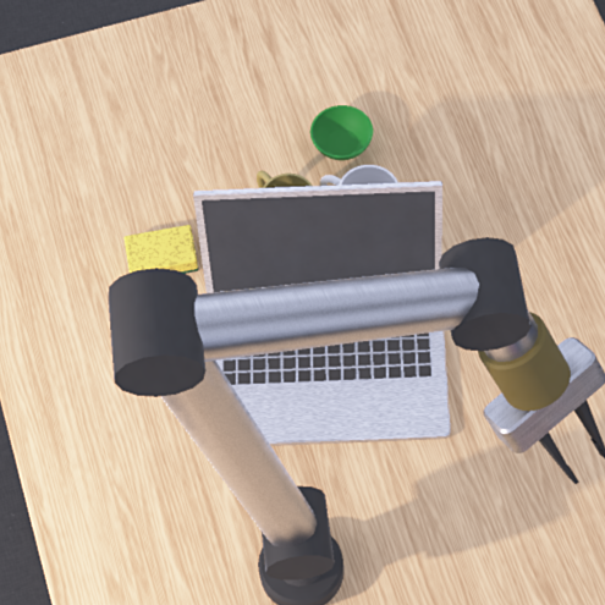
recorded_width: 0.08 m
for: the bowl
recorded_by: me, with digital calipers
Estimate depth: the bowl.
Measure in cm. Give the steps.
True size ~ 8.0 cm, as given
Edge pixels: (311, 132), (372, 132)
Size in the image = 372 - 311 = 61 px
Focal length ~ 1670 px
Distance = focal length * true size / size in the image = 1670 * 8.0 / 61 = 219.0 cm
